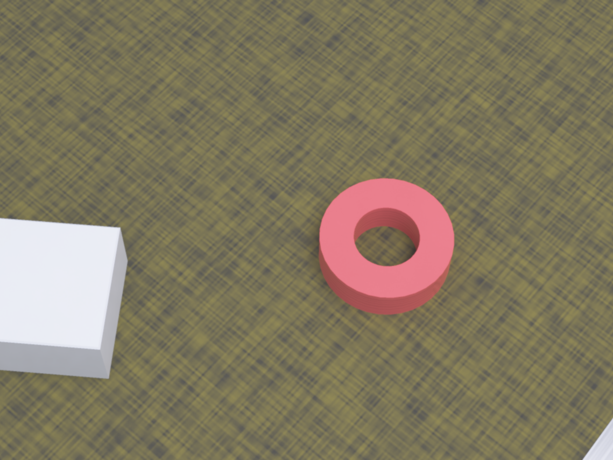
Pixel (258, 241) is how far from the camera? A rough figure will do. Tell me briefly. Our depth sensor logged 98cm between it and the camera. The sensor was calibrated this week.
The distance from the camera to pixel (258, 241) is 98cm.

